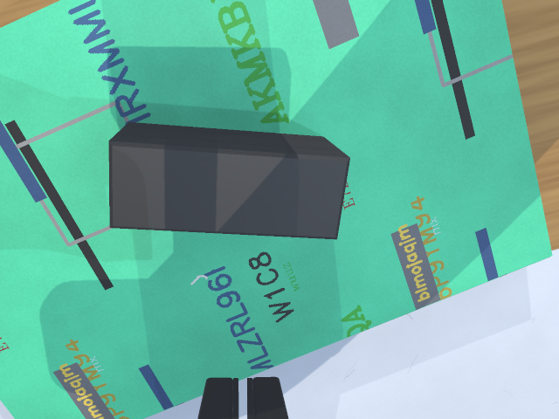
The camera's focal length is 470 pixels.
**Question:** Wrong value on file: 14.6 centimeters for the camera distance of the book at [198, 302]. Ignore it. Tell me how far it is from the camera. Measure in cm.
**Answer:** Around 19 centimeters.

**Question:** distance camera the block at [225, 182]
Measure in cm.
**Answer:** Around 13.6 centimeters.

